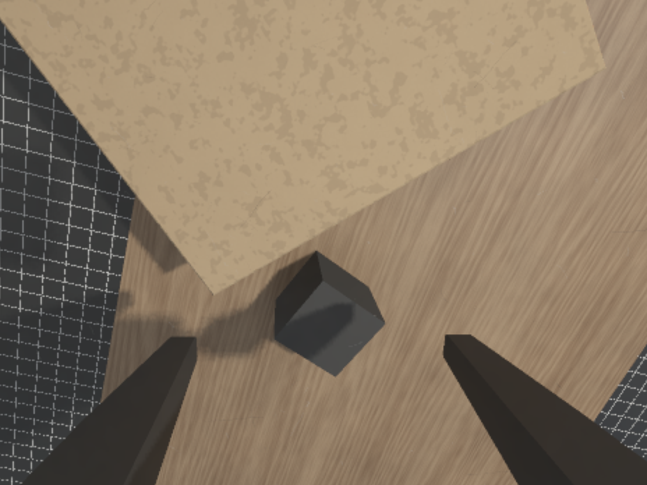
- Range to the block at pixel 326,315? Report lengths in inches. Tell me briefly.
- The block at pixel 326,315 sits about 6.4 in away.
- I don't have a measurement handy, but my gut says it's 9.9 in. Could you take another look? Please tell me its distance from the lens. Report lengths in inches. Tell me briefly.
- Maybe 6.4 in.
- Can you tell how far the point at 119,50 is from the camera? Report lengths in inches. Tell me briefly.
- About 3.9 in from the camera.
